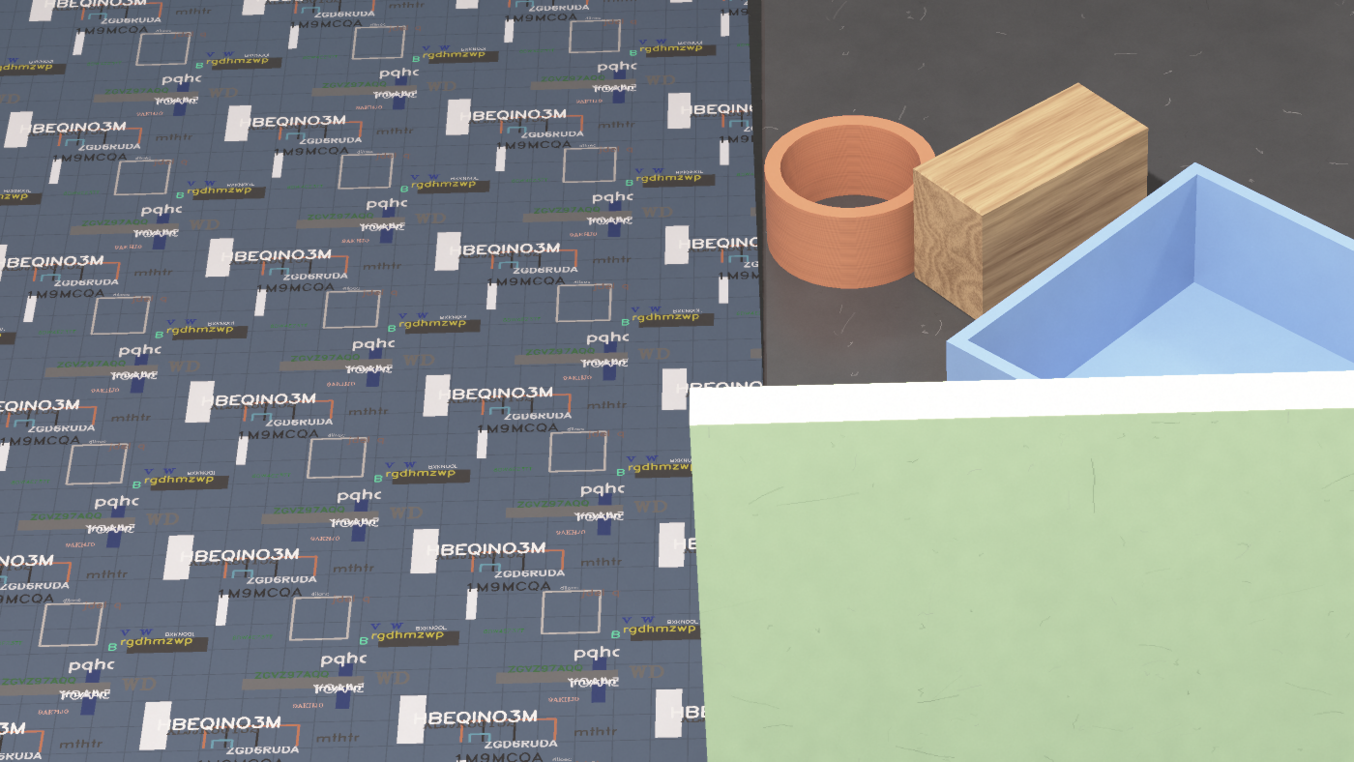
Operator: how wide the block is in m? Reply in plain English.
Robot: The physical width of the block comes out to 0.08 metres.
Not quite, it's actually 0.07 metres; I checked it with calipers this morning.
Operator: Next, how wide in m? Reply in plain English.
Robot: Edge to edge, the block spans 0.07 metres.
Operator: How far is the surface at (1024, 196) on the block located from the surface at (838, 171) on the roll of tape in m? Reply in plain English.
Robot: As the crow flies, the surface at (1024, 196) on the block to the surface at (838, 171) on the roll of tape is 0.13 metres.
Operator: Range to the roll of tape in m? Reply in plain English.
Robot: The roll of tape has a depth from the camera of 2.4 metres.
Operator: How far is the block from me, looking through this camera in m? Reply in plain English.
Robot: Relative to the camera, the block sits at a depth of 2.29 metres.
